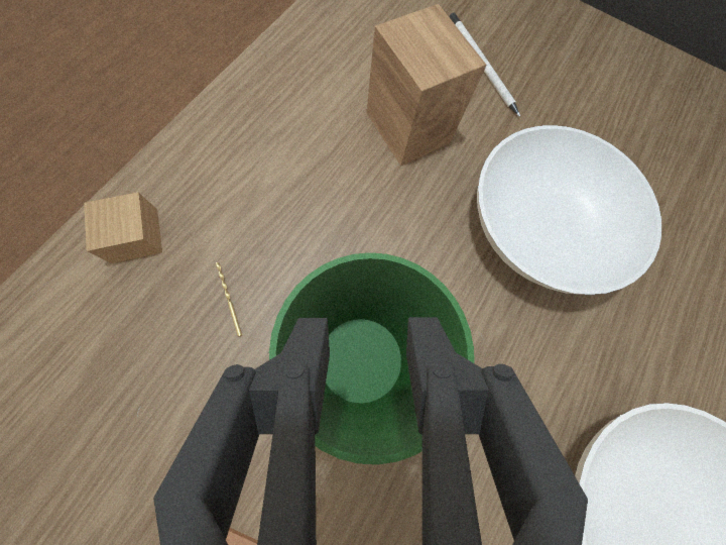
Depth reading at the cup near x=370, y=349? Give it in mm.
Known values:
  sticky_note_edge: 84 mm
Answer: 245
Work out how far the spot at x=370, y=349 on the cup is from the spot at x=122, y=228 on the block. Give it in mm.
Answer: 193
